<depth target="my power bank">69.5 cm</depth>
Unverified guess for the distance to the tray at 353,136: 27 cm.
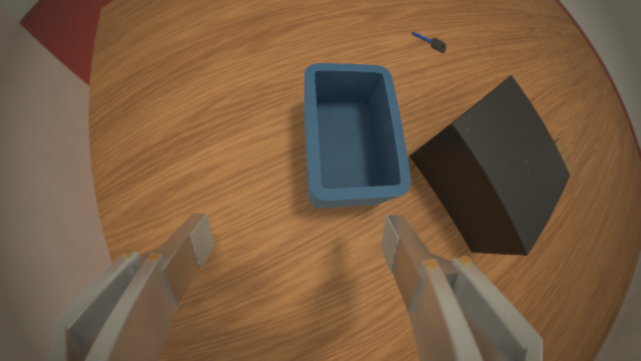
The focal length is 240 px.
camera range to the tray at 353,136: 20.4 cm
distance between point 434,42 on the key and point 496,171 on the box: 19.1 cm
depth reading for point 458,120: 13.8 cm
